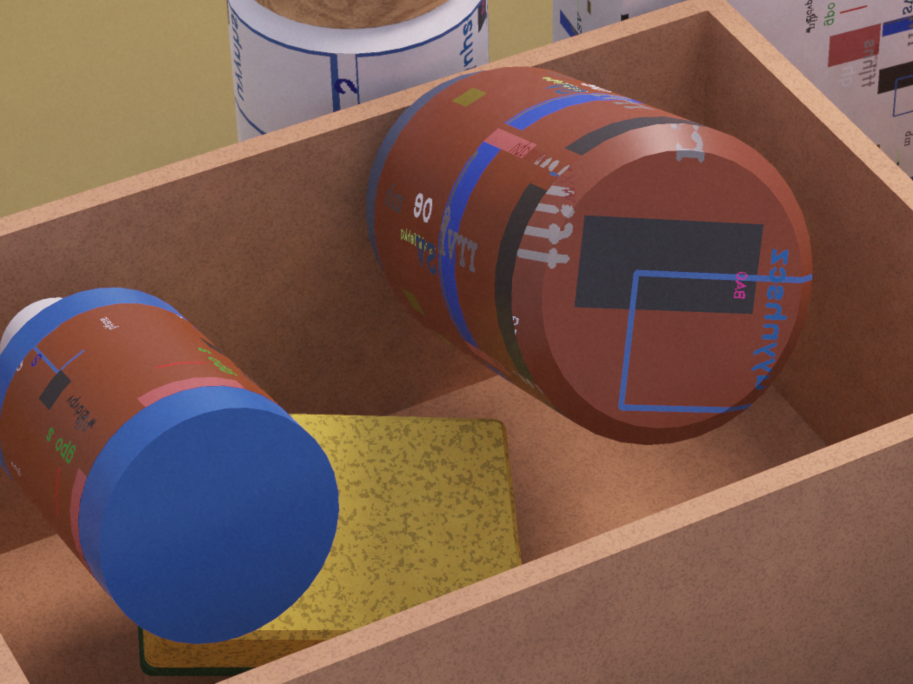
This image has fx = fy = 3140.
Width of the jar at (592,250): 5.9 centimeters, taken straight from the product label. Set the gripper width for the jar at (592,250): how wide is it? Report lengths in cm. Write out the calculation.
Physical size = 5.9 cm (from the question)
Answer: 5.9 cm
